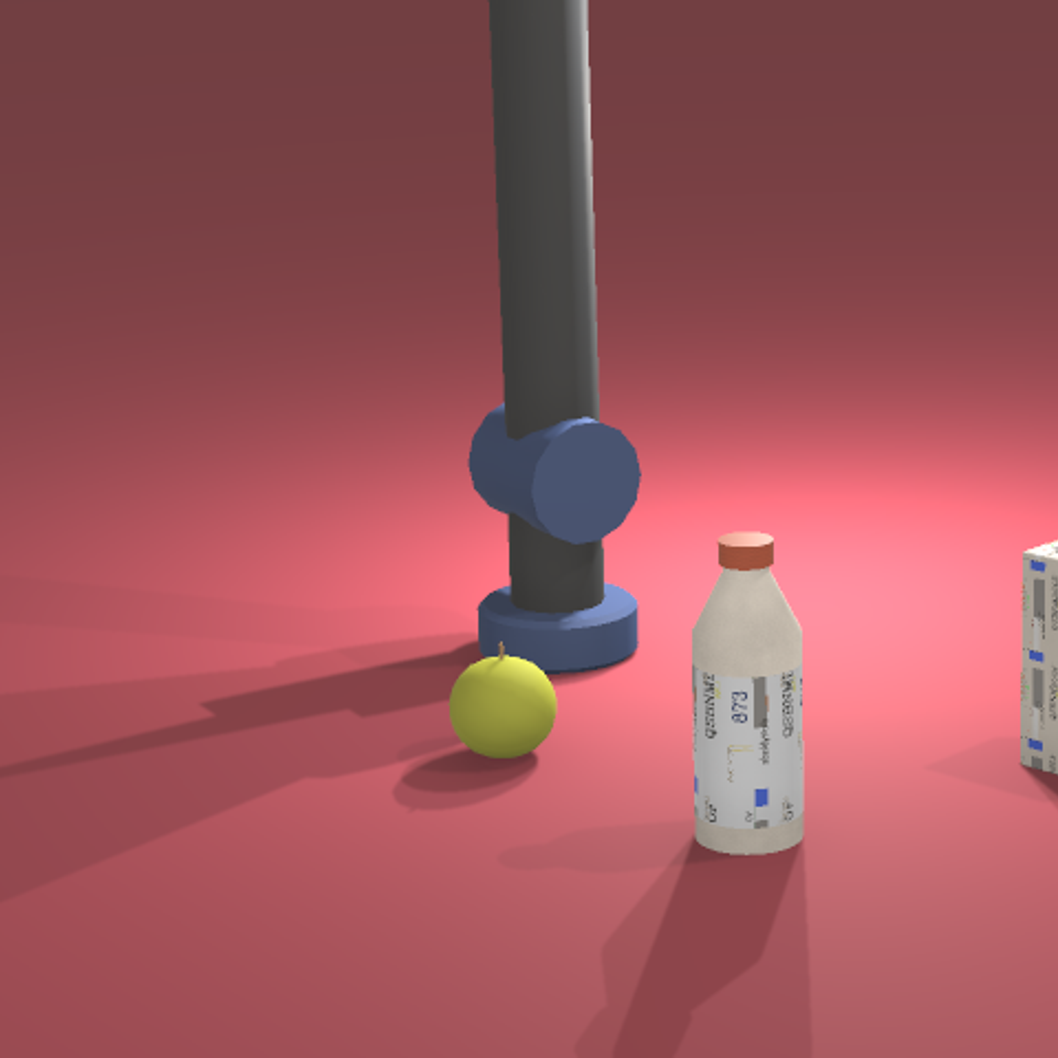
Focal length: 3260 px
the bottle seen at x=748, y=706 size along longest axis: 0.2m
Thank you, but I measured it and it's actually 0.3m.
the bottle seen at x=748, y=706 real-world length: 0.3m
